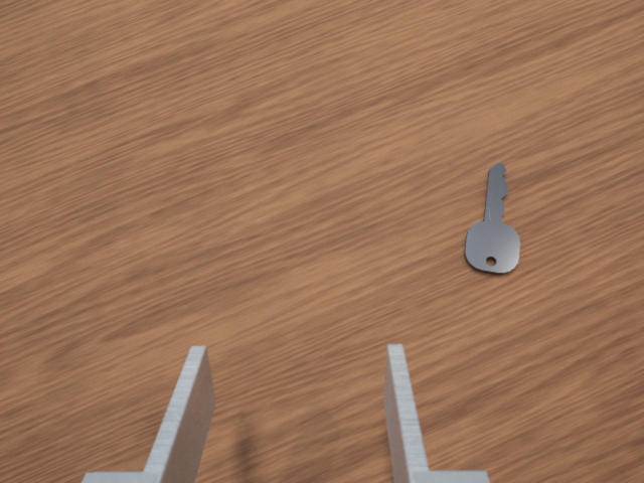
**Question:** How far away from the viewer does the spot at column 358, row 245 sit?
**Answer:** The depth is 0.194 metres.

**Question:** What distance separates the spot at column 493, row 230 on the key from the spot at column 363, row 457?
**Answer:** Roughly 0.099 metres in a straight line.

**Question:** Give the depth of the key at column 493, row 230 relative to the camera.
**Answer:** It's 0.187 metres away.

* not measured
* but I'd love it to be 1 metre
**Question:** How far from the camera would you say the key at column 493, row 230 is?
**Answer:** Its depth is about 0.187 metres.

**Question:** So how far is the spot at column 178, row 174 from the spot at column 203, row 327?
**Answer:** They're about 0.07 metres apart.

